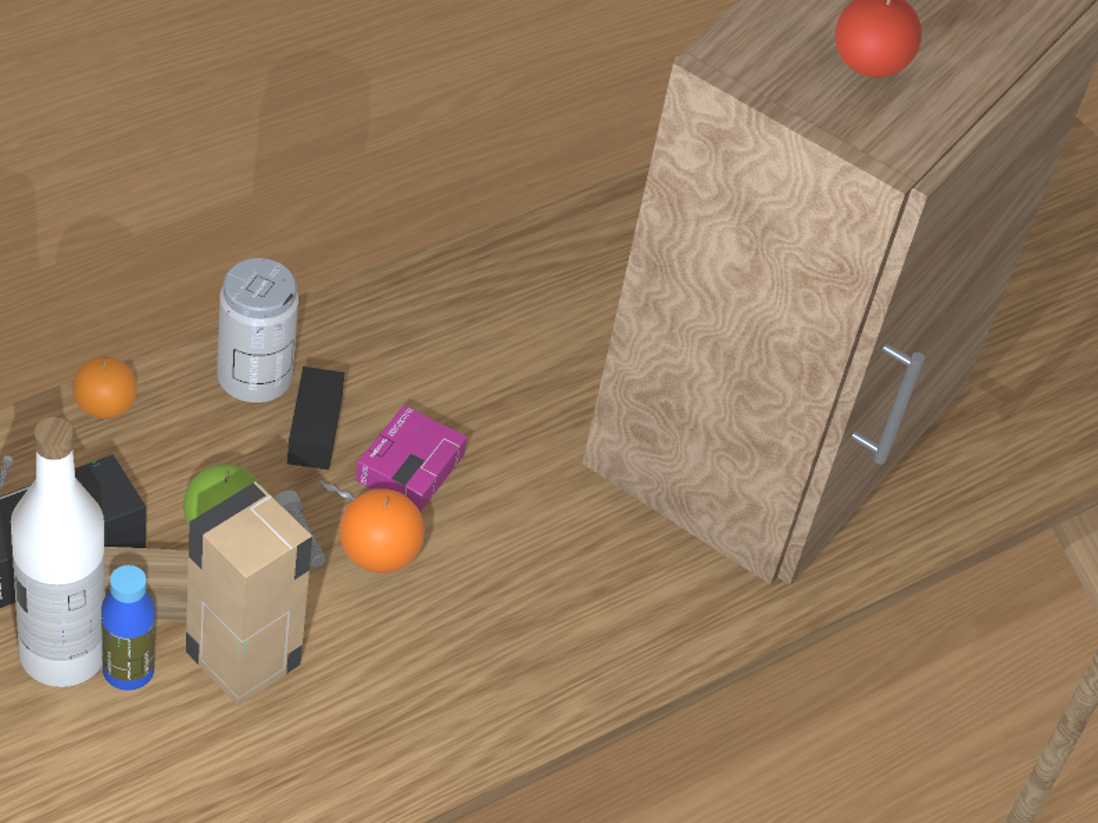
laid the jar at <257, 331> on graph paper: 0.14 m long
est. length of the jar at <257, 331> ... 0.14 m
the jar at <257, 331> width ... 0.07 m
